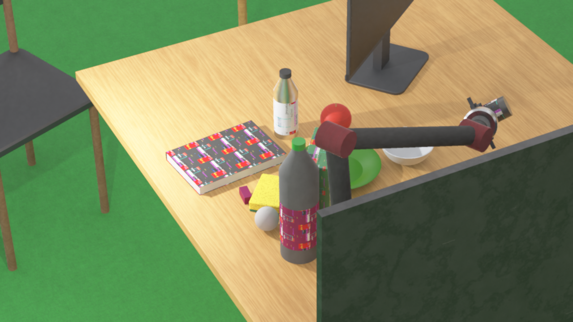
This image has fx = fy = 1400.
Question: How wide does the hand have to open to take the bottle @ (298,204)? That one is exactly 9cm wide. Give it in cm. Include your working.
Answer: Actual span ≈ 9.0 cm (given)
No estimate is needed, so the answer is 9.0 cm.
